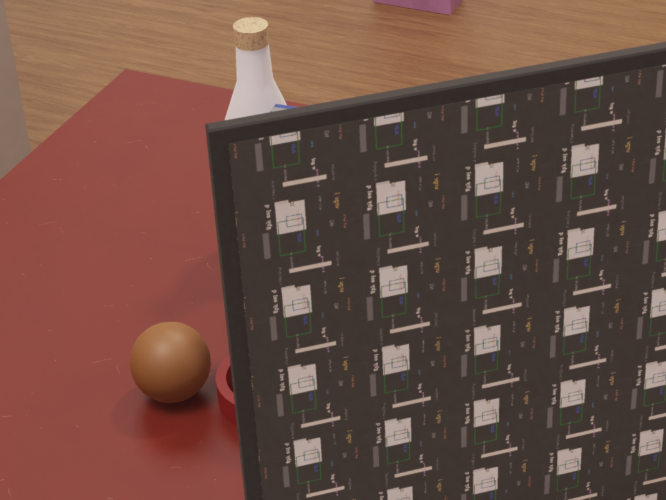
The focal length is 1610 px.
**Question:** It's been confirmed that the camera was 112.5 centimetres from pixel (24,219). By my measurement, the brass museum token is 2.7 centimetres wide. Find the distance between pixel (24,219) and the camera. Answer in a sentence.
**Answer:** I'll go with the given 112.5 centimetres.

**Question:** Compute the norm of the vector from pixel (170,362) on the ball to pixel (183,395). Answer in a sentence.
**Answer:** It comes to 2.5 centimetres.

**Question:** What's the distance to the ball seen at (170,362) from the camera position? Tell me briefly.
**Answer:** Depth: 92.6 centimetres.

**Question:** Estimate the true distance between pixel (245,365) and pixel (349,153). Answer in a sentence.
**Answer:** I get 9.6 centimetres.

